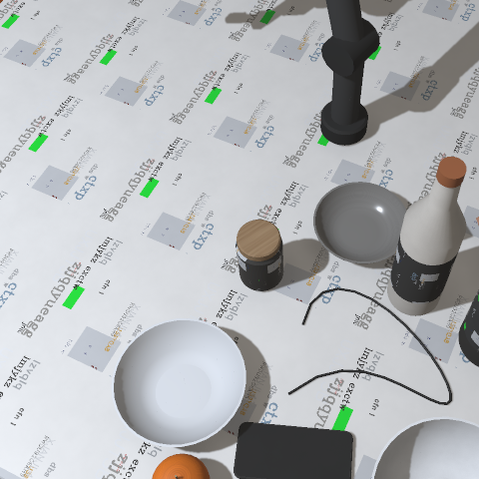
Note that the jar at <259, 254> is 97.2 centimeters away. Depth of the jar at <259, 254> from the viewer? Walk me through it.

Depth ~ 97.2 cm (given)
There's nothing to calculate: the depth is 97.2 cm.
